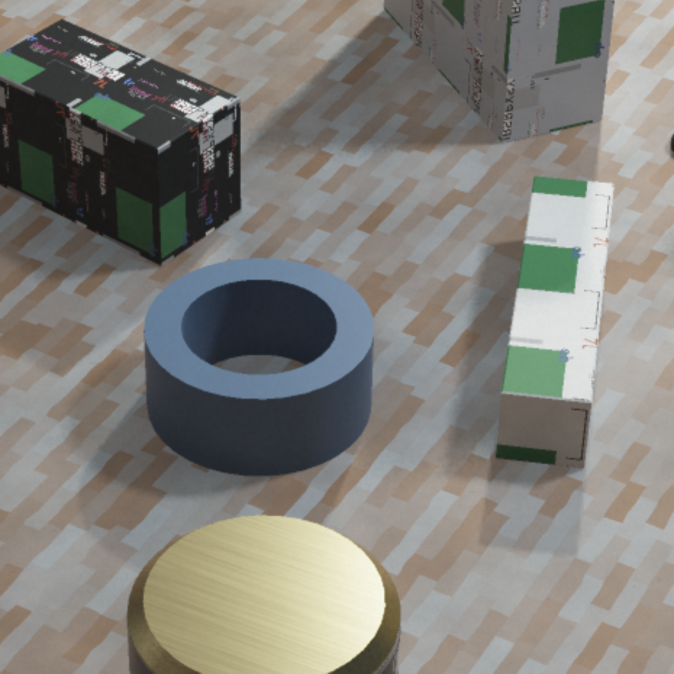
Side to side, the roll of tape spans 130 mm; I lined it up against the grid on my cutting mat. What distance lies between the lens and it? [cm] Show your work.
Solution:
Physical size ≈ 13.0 cm (as stated)
Edge pixels: (145, 367), (371, 367)
Size in the image = 371 - 145 = 226 px
Focal length ≈ 2300 px
Distance = focal length · physical size / size in the image = 2300 · 13.0 / 226 = 132.3 cm
